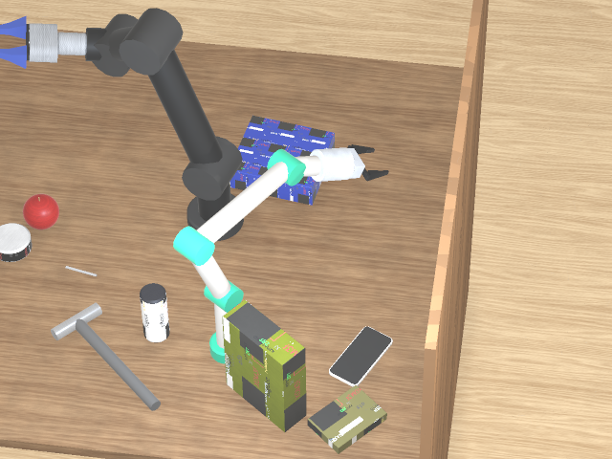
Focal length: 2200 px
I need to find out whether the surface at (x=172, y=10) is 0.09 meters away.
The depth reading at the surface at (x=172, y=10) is 6.28 meters.
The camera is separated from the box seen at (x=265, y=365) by 4.21 meters.
